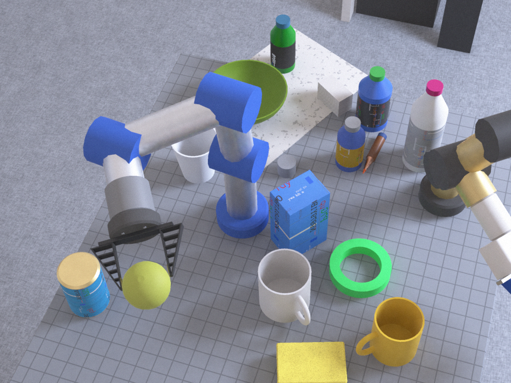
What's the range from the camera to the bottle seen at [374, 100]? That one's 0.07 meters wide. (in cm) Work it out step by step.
True span = 7.0 cm (your figure)
Edge pixels: (357, 97), (390, 101)
Span in pixels = √((390 - 357)² + (101 - 97)²) = 33 px
Focal length ≈ 840 px
Depth = focal length · true span / span in pixels = 840 · 7.0 / 33 = 178.2 cm
